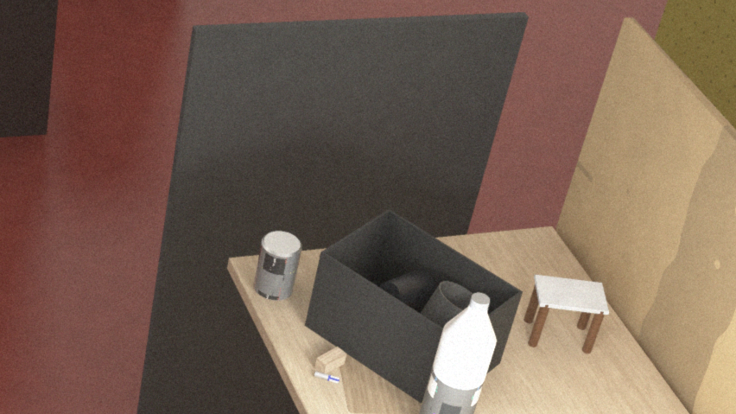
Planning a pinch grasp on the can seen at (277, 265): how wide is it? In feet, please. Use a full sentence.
The physical width of the can seen at (277, 265) comes out to 0.2 feet.
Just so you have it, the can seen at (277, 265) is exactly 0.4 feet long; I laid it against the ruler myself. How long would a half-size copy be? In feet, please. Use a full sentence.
Going by the figure you gave, it's 0.2 feet.
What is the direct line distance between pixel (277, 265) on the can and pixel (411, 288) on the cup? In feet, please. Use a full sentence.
Pixel (277, 265) on the can and pixel (411, 288) on the cup are 0.8 feet apart.
